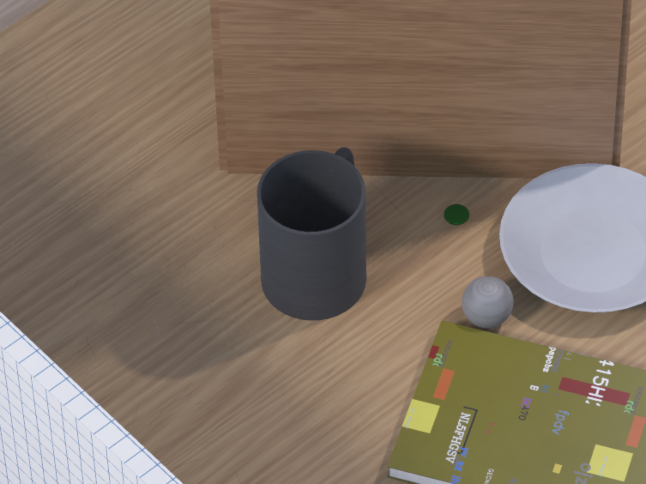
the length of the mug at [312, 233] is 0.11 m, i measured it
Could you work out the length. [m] 0.11 m
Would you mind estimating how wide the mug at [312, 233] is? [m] approximately 0.07 m
